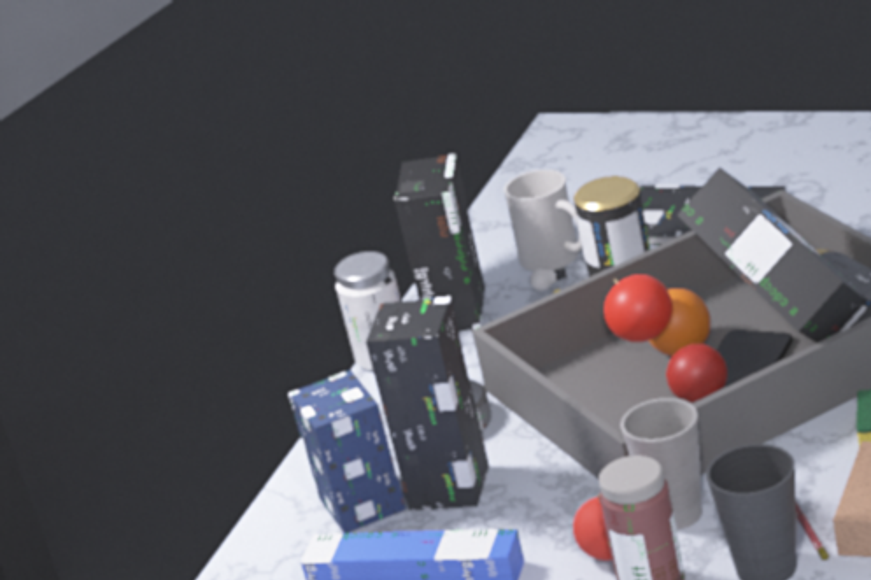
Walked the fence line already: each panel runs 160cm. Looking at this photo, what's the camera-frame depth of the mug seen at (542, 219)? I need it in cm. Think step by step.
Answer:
Physical size ≈ 11.7 cm
Opposite edges: (533, 170), (554, 268)
Size in the image = sqrt((554 - 533)^2 + (268 - 170)^2) = 100 px
Focal length ≈ 2400 px
Distance from the camera = focal length * physical size / size in the image = 2400 * 11.7 / 100 = 280.8 cm
